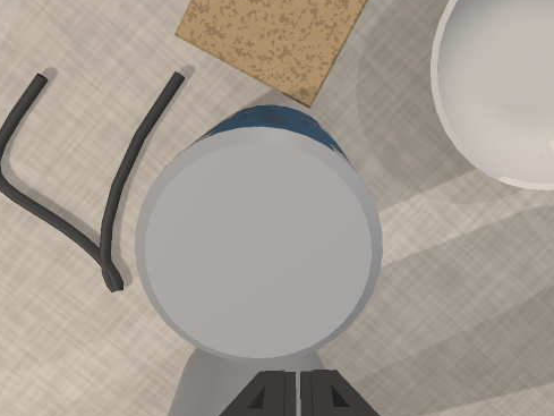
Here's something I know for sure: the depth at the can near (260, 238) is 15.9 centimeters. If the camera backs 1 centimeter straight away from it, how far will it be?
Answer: 16.9 centimeters
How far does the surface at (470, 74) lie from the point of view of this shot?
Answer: Around 24.8 centimeters
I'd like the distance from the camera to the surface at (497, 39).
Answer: Around 24.4 centimeters
